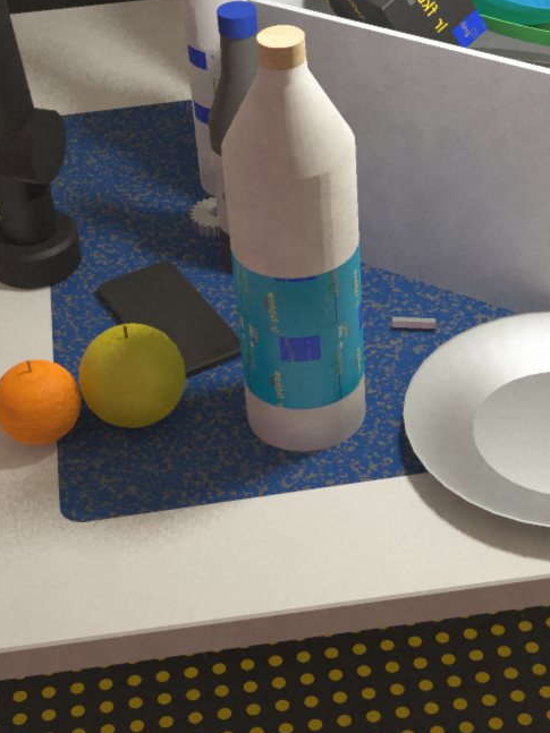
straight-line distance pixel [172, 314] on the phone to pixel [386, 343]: 6.8 inches.
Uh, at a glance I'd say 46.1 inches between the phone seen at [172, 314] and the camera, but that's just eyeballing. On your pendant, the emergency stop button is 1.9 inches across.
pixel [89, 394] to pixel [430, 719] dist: 31.4 inches.
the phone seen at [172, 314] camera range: 50.6 inches.
